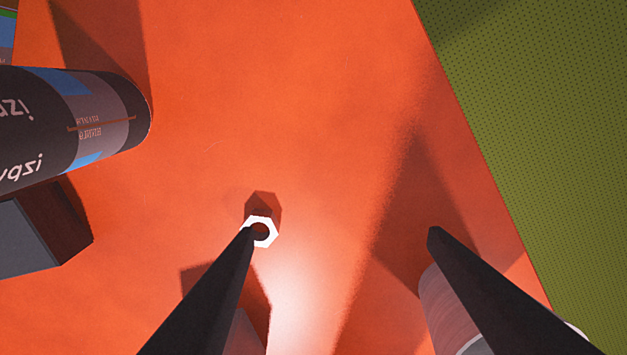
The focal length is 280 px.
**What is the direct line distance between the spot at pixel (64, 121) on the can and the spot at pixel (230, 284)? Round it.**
Close to 11 cm.

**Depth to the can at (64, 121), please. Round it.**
Roughly 12 cm.

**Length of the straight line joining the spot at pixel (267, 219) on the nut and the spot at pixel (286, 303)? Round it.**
Just about 9 cm.

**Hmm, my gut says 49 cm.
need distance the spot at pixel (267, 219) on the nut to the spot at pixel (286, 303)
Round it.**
Estimated: 9 cm.

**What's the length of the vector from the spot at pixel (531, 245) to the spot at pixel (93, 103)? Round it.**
Roughly 162 cm.

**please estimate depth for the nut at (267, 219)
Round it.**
Around 21 cm.

